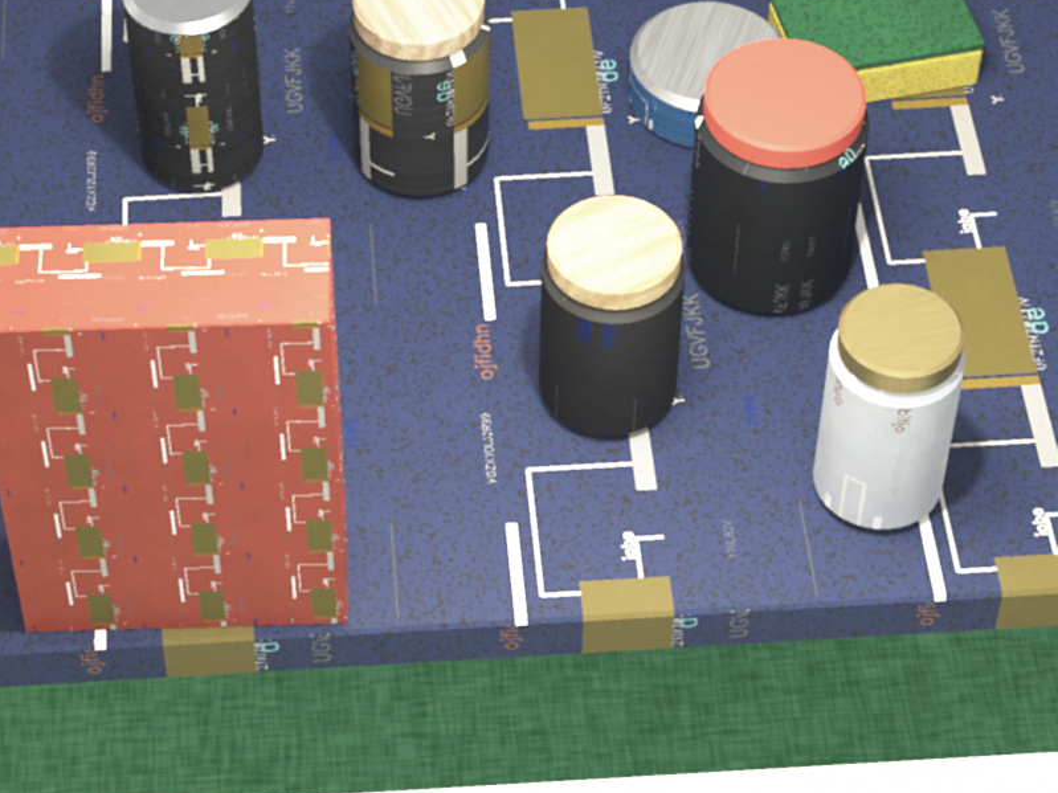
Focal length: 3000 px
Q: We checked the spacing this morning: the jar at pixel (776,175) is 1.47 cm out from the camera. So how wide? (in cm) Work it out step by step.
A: 1.47 cm can't be right, so I'll go by the picture.
Depth ≈ 147.1 cm
Endpoints: (693, 167), (860, 184)
Size in pixels = √((860 - 693)² + (184 - 167)²) = 168 px
Actual size = depth × size in pixels / focal length = 147.1 × 168 / 3000 = 8.2 cm
